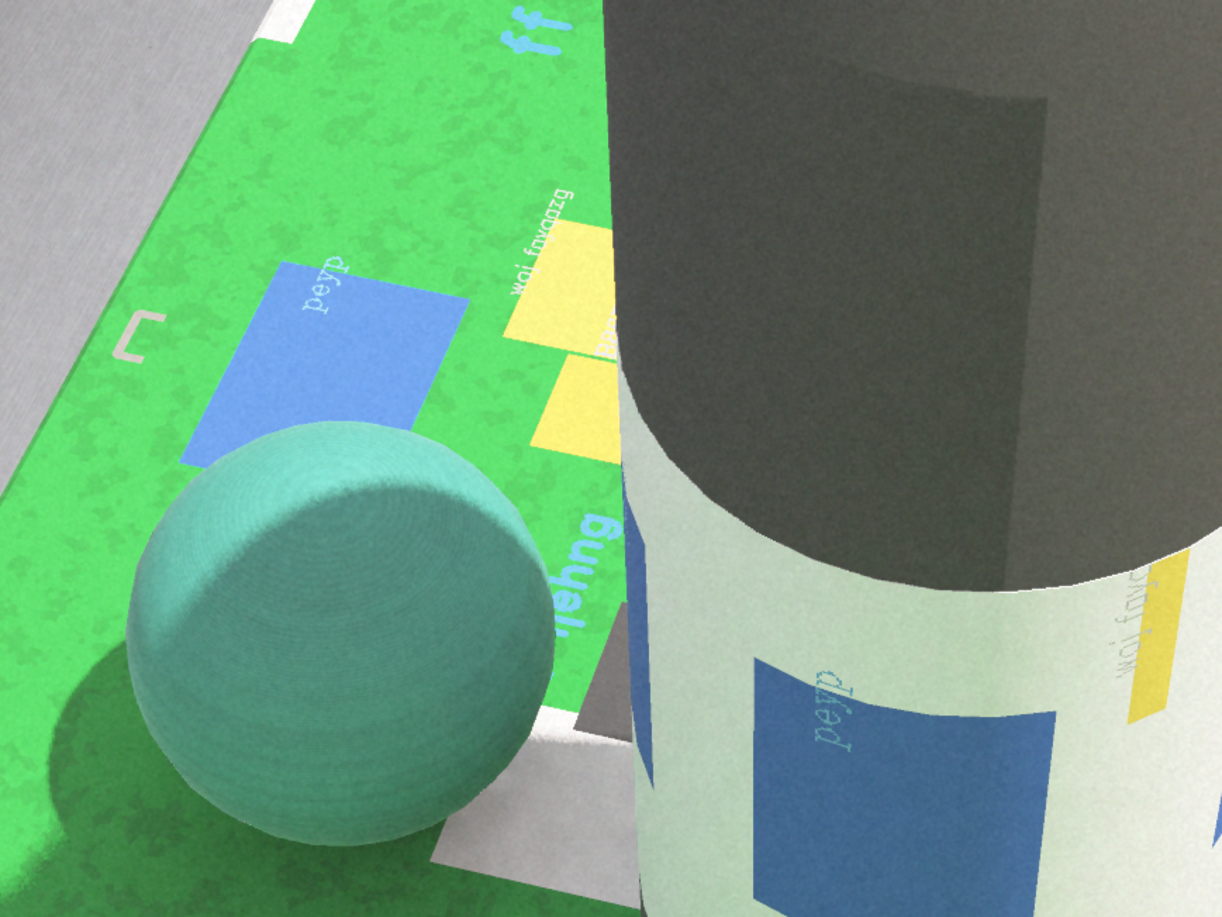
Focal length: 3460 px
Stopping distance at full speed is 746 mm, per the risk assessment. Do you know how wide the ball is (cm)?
6.5
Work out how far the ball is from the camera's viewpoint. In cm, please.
51.1
